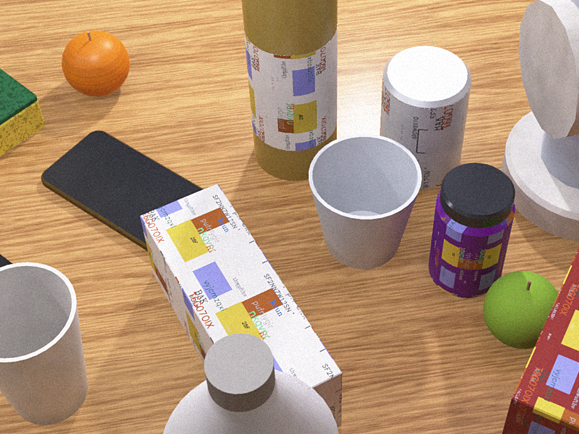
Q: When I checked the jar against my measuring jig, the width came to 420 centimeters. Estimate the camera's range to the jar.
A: Maybe 77 centimeters.
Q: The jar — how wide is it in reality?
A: It looks closer to 6 centimeters, so I'd double-check that 420 centimeters.
